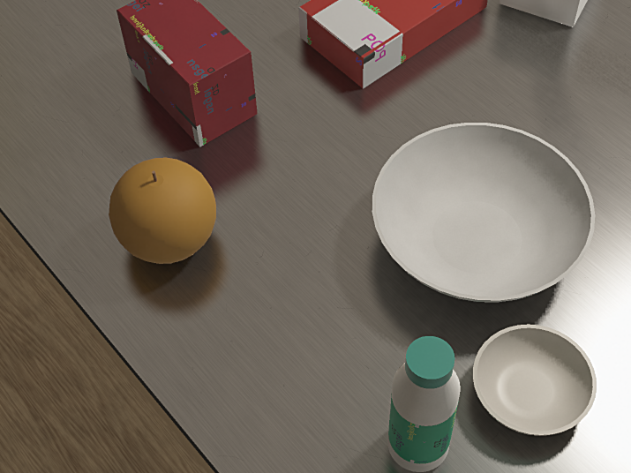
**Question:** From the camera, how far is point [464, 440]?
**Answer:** 743 millimetres

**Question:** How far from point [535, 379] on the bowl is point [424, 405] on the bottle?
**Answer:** 148 millimetres

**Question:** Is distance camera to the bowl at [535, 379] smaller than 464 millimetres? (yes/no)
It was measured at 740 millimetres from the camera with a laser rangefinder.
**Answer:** No

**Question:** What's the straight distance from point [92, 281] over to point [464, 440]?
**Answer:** 308 millimetres

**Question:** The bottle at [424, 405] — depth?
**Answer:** 630 millimetres

